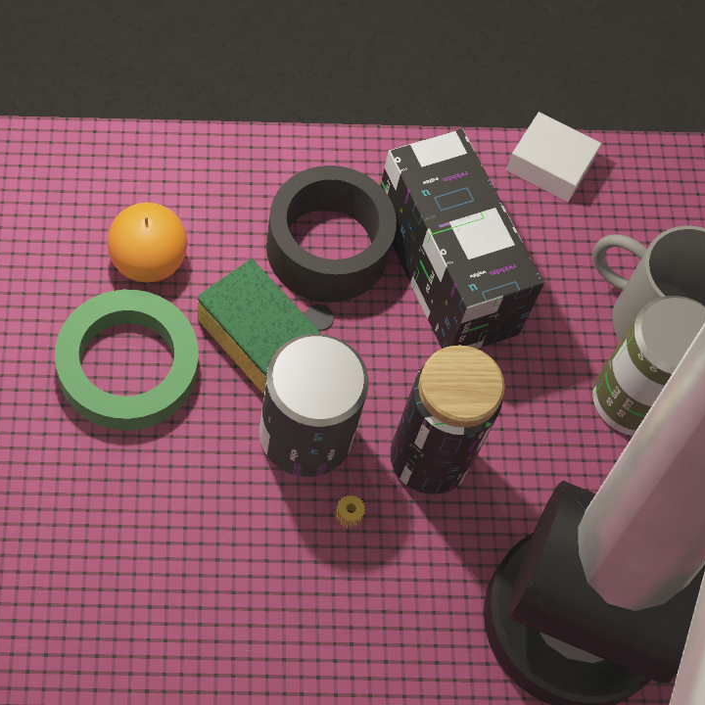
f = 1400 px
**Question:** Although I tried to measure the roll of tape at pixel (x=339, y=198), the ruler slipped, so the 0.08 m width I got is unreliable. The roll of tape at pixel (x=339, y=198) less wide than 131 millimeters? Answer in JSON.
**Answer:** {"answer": true}

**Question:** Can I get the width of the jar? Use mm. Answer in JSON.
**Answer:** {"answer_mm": 60}

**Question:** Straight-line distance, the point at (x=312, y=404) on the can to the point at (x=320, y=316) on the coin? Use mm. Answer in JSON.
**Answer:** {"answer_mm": 168}

